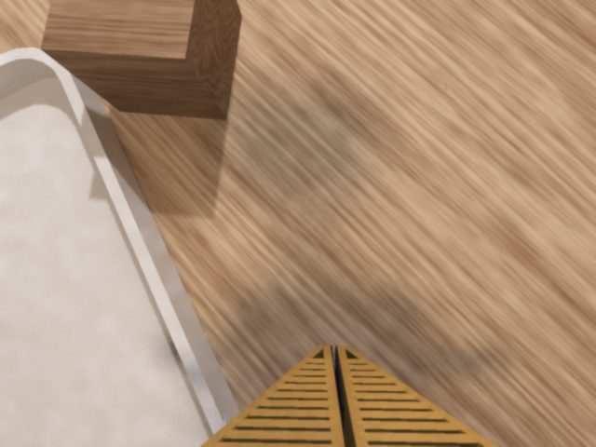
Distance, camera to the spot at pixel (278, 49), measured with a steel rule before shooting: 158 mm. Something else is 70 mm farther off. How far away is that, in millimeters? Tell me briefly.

That comes to 228 mm.

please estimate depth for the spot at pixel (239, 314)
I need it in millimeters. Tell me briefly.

Relative to the camera, the spot at pixel (239, 314) sits at a depth of 145 mm.

